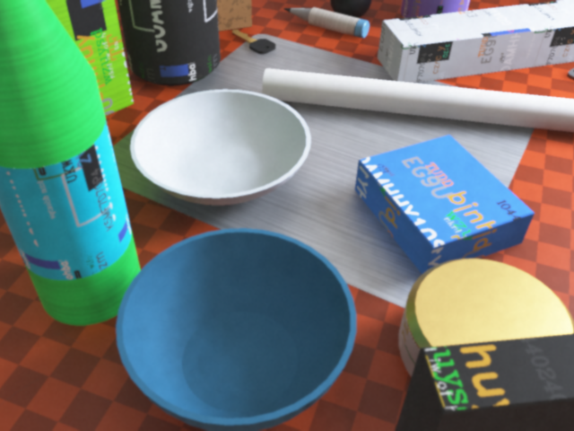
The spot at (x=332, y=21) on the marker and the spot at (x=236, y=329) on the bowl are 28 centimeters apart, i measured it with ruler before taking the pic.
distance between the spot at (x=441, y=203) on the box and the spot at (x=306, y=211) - 7 centimeters
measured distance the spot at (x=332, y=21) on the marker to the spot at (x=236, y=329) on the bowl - 28 centimeters
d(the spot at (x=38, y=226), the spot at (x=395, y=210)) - 16 centimeters
